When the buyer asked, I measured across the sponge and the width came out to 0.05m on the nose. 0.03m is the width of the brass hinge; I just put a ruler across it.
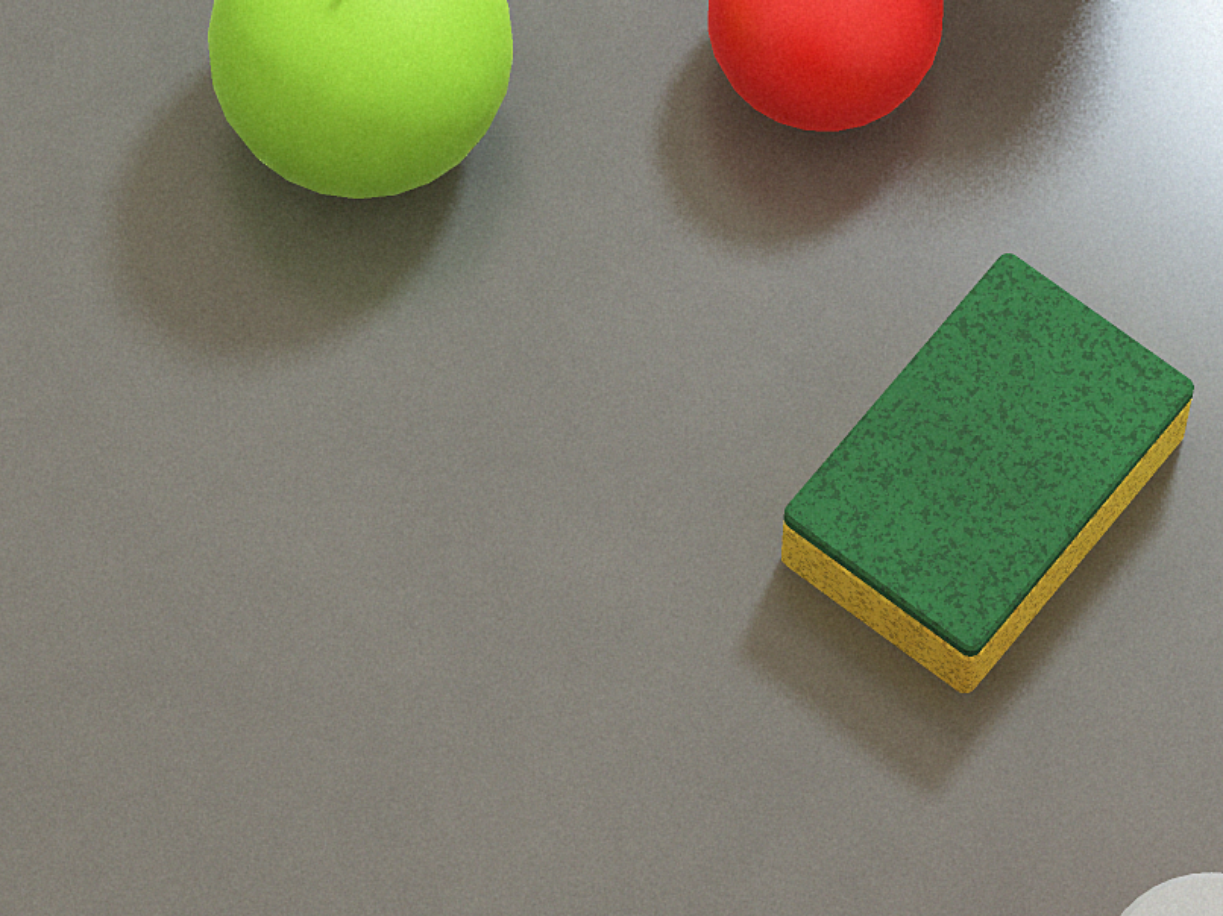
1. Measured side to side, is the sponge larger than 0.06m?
No.
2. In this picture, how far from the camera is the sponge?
1.26m.
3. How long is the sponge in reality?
0.08m.
